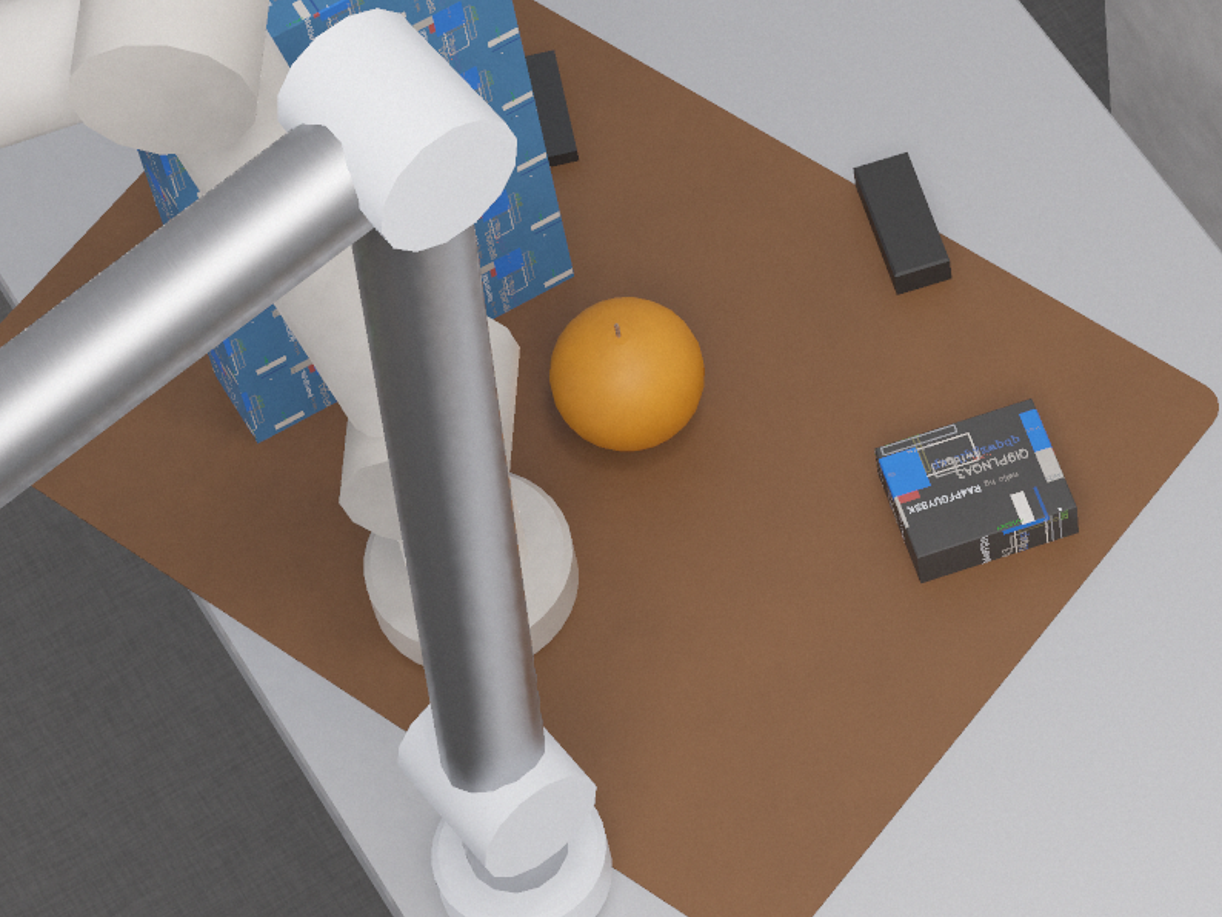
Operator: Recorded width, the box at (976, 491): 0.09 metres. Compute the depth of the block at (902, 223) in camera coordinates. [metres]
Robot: Approximately 2.72 metres
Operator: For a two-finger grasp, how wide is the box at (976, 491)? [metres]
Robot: 0.09 metres
